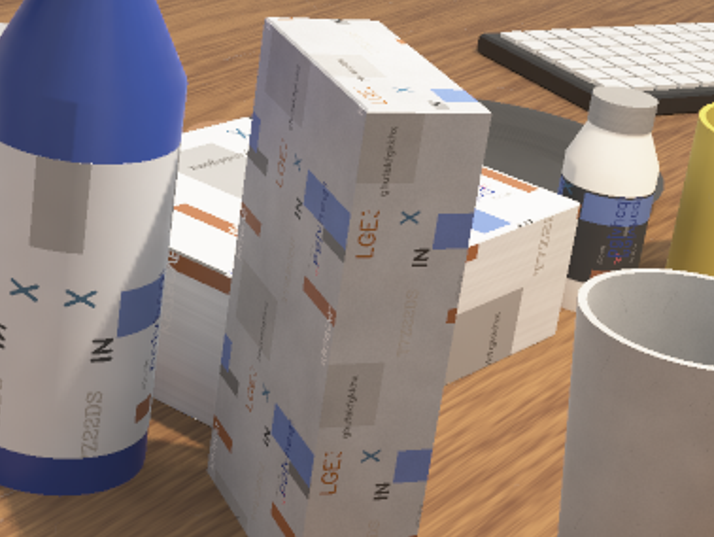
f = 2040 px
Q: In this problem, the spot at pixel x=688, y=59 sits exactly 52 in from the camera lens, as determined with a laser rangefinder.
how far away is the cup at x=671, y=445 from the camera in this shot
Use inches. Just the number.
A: 25.2
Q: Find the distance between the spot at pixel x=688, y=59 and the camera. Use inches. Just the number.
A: 52
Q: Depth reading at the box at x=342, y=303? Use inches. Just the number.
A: 25
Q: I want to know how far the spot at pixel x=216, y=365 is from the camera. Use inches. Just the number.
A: 30.6
